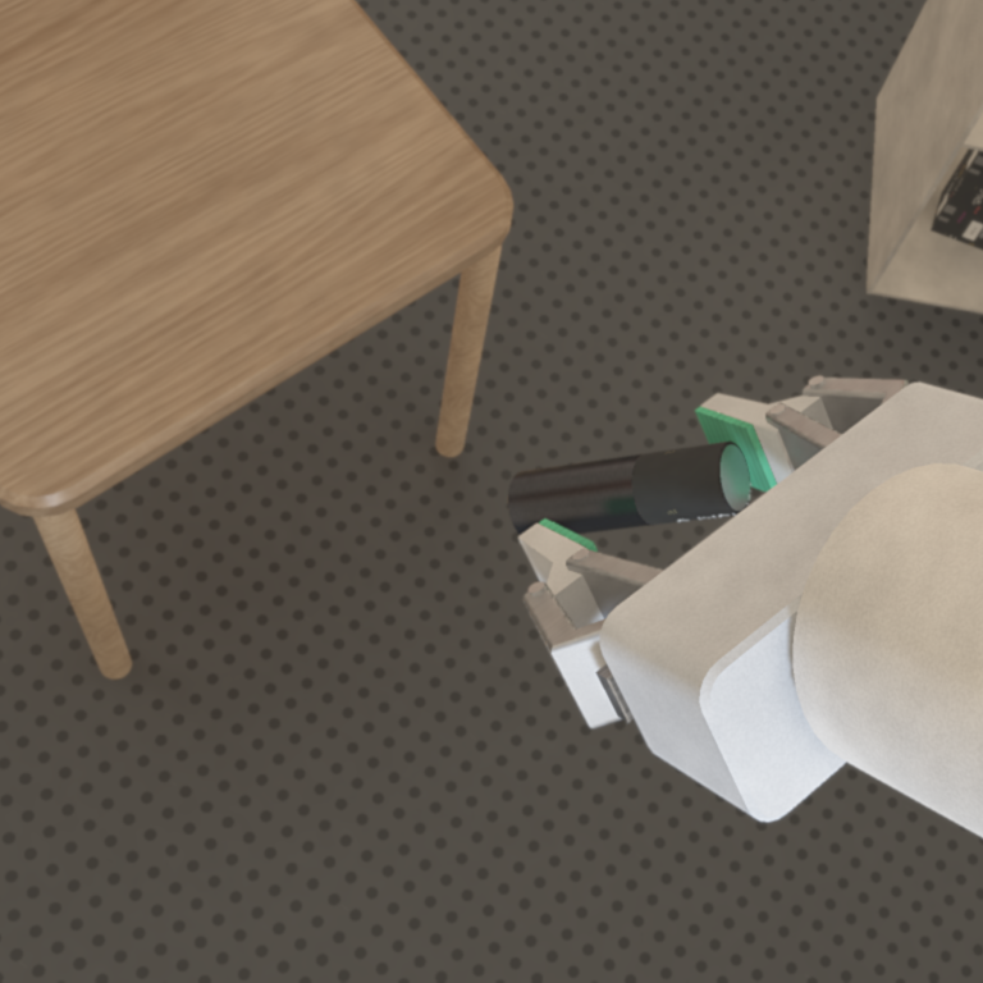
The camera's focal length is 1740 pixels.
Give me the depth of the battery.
493 mm
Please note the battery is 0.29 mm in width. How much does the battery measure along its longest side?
73 mm
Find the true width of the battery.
Roughly 20 mm. The 0.29 mm figure must have the wrong number or unit.
